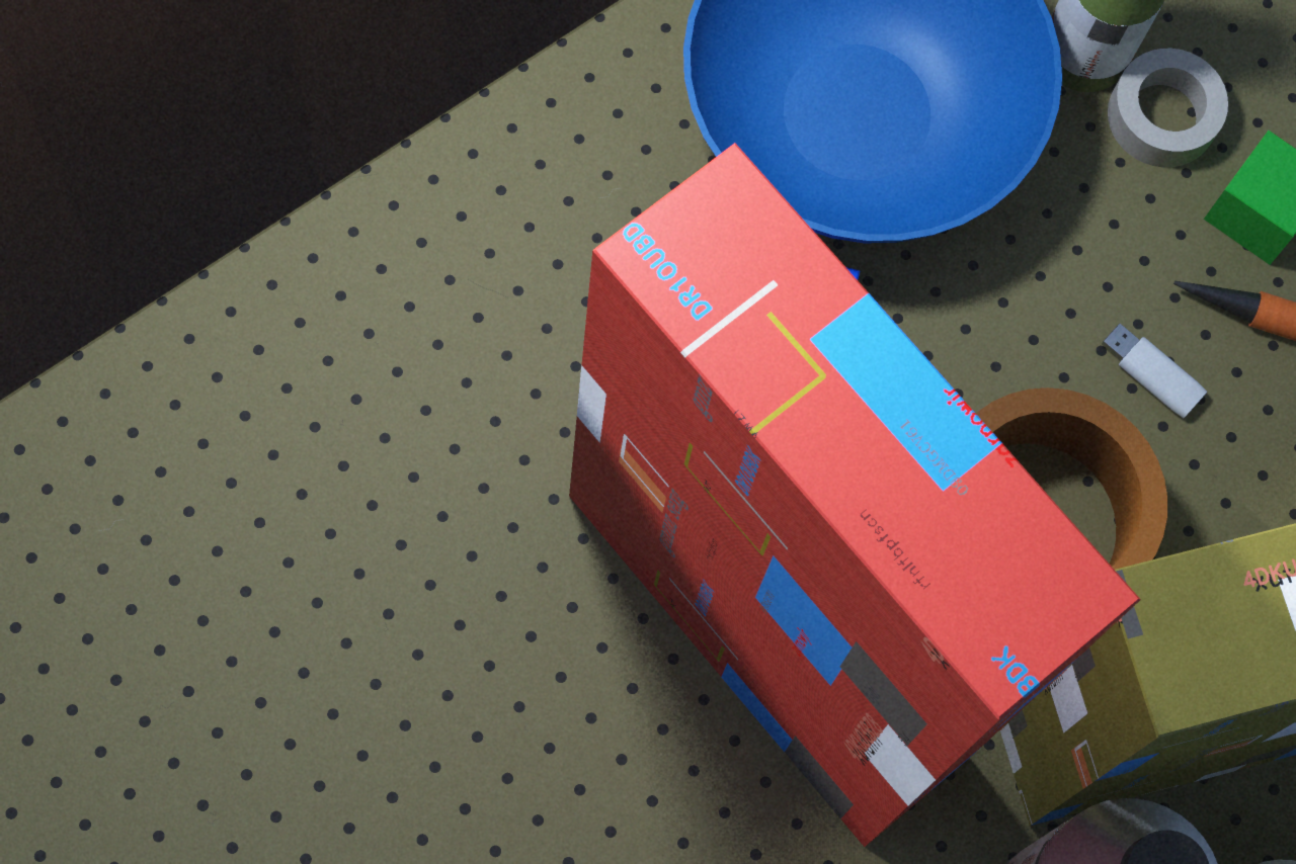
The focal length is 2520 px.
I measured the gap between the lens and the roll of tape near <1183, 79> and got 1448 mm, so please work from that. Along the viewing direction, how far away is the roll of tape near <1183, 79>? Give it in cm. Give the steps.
Depth = 144.8 cm (as stated)
So the depth is 144.8 cm.
